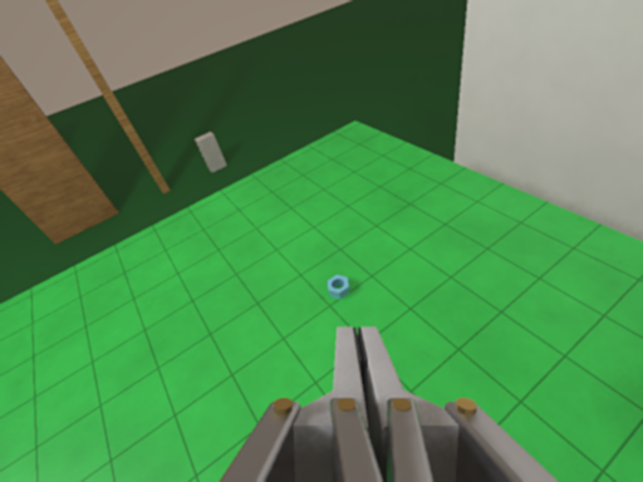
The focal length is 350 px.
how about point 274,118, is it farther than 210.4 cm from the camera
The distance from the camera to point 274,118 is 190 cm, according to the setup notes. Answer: No.
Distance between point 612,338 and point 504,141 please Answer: 39.5 cm.
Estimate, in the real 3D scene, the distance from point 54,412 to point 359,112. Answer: 175.1 cm.
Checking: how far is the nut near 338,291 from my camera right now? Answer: 24.1 cm.
